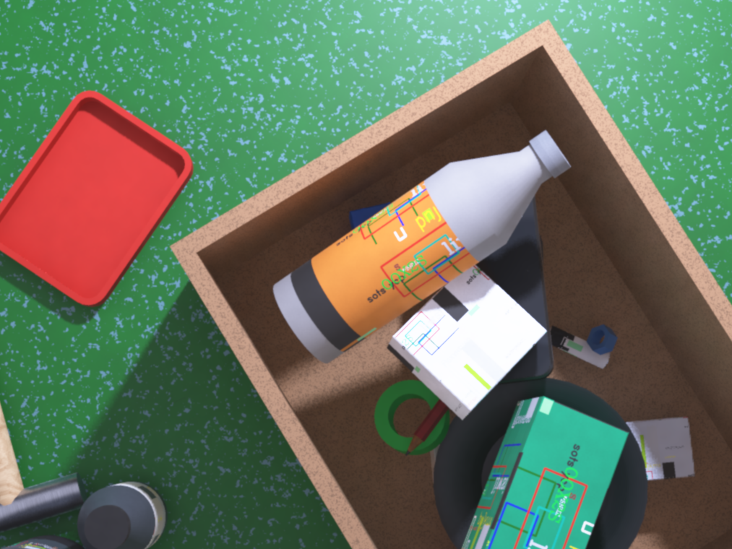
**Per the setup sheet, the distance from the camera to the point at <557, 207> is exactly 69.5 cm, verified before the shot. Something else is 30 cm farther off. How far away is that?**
99.5 cm.

